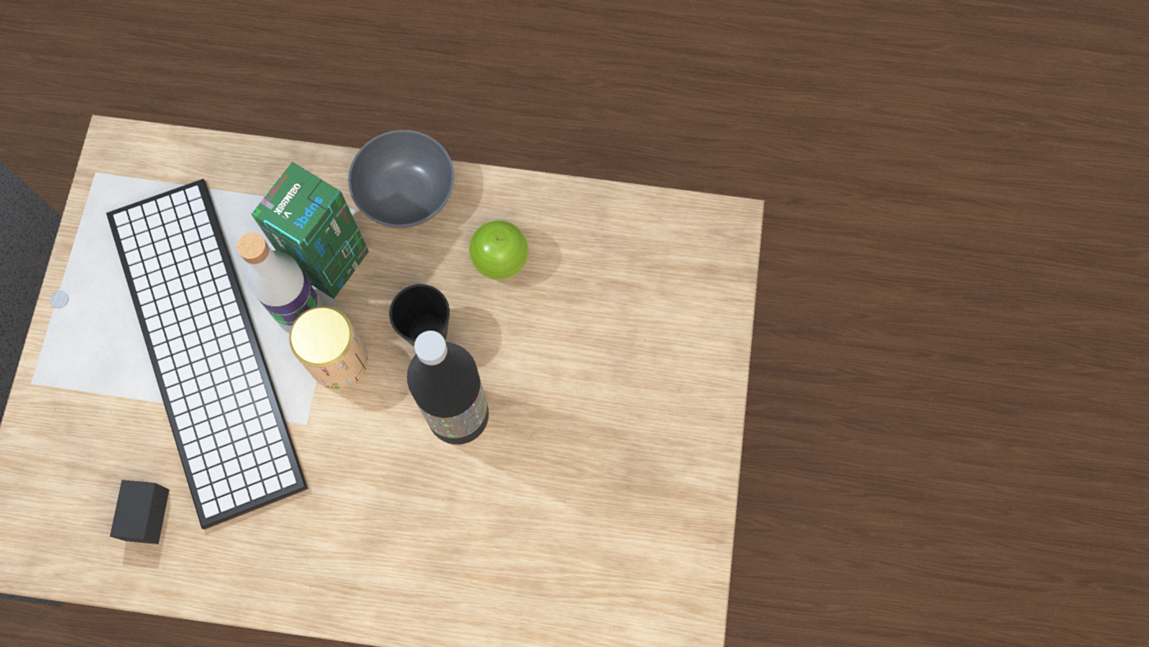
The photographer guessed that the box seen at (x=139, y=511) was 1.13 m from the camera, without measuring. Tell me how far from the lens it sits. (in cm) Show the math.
Actual size ≈ 5.4 cm
Edge pixels: (116, 507), (163, 516)
Size in pixels = √((163 - 116)² + (516 - 507)²) = 48 px
Focal length ≈ 1110 px
Distance from the camera = focal length × actual size / size in pixels = 1110 × 5.4 / 48 = 124.9 cm
